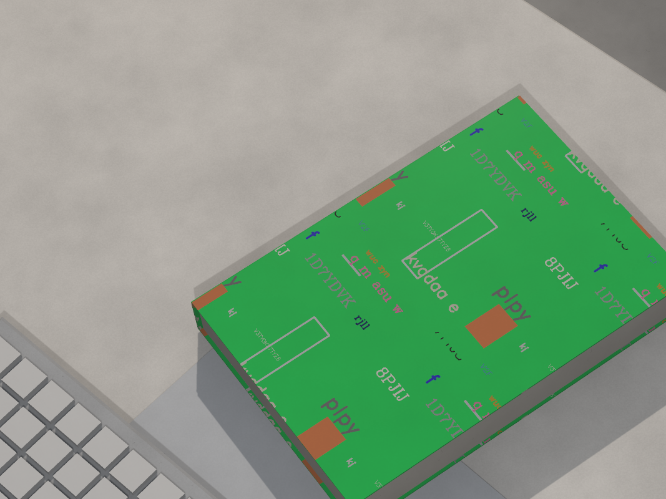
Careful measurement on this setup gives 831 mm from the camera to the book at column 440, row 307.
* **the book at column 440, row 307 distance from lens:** 831 mm
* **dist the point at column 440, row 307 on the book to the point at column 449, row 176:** 57 mm
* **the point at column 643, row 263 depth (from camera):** 834 mm
